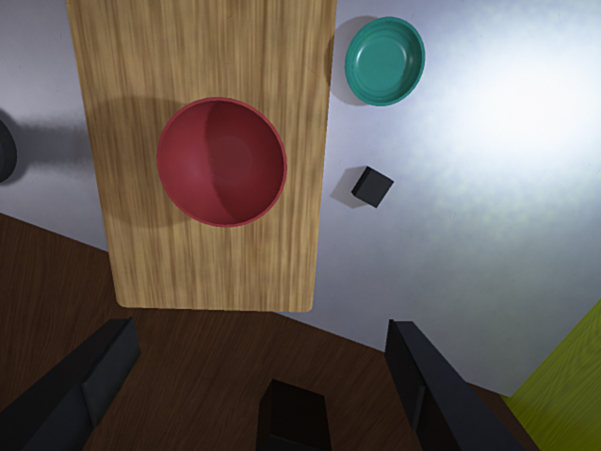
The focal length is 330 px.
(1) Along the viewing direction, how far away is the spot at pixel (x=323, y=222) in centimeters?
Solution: Roughly 39.2 cm from the viewpoint.
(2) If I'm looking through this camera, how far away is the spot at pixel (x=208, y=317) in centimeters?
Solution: Close to 144.5 cm.
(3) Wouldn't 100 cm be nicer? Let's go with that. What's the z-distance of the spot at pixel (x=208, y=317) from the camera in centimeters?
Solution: I'd say 144.5 cm.
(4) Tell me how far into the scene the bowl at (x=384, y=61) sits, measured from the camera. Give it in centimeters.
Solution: About 33.1 cm from the camera.
